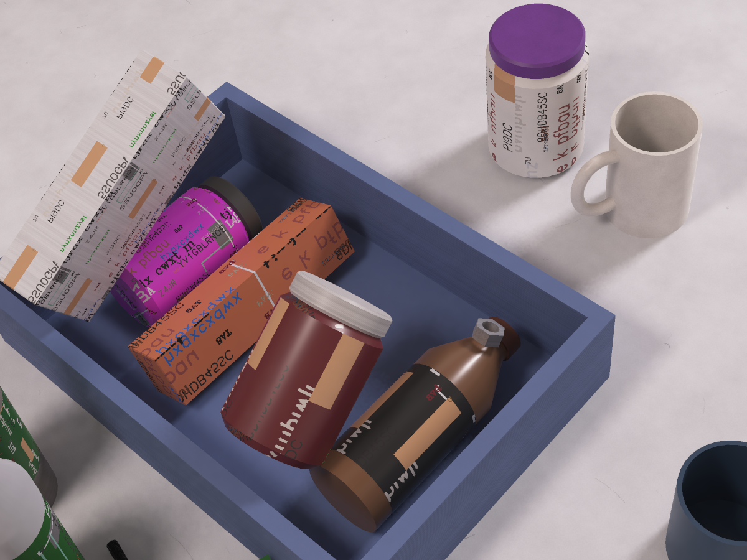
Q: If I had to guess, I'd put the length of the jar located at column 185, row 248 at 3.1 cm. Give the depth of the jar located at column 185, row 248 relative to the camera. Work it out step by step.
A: Physical size ≈ 12.4 cm
Opposite edges: (118, 301), (242, 194)
Size in pixels = √((242 − 118)² + (301 − 194)²) = 164 px
Focal length ≈ 1220 px
Depth = focal length × physical size ÷ size in pixels = 1220 × 12.4 ÷ 164 = 92.2 cm
